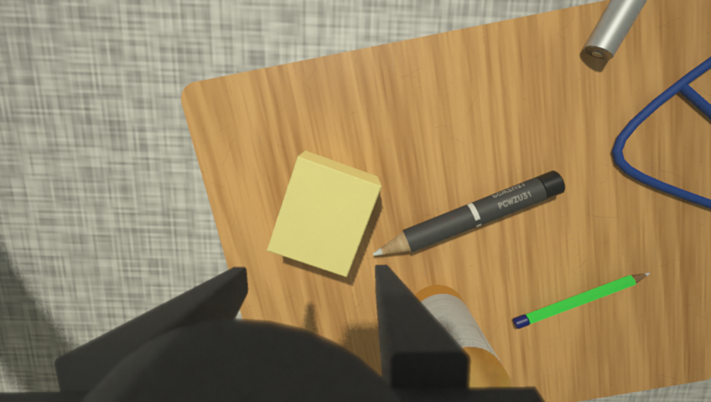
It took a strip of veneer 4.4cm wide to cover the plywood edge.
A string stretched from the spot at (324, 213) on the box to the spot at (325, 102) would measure 7.8cm.
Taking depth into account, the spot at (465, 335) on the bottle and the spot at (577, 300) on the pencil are 11.8cm apart.
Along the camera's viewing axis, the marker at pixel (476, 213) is 25.4cm out.
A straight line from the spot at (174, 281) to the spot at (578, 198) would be 30.3cm long.
